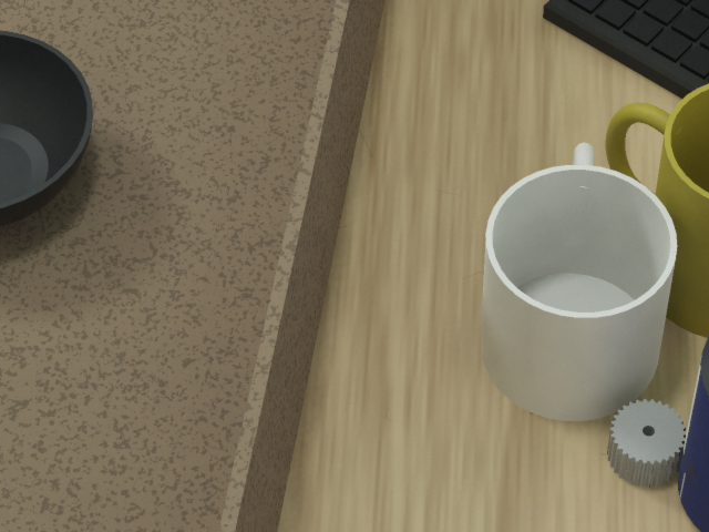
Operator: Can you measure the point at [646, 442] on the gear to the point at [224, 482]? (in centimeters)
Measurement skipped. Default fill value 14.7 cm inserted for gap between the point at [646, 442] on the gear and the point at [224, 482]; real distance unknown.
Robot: 20.4 cm
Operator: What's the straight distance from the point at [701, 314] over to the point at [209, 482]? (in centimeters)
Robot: 25.8 cm
